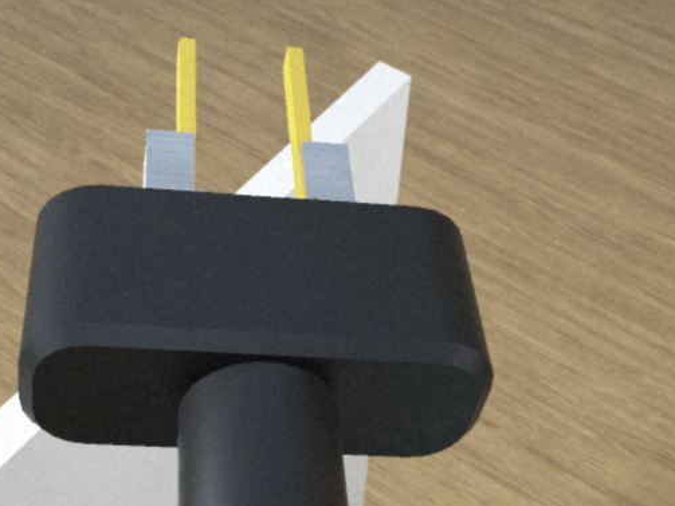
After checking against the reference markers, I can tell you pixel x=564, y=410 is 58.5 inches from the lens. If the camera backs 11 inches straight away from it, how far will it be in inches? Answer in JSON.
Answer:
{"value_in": 69.5}
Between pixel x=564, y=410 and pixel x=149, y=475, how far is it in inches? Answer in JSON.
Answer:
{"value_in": 38.6}
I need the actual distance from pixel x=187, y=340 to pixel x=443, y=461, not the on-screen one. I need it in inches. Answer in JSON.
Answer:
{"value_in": 45.4}
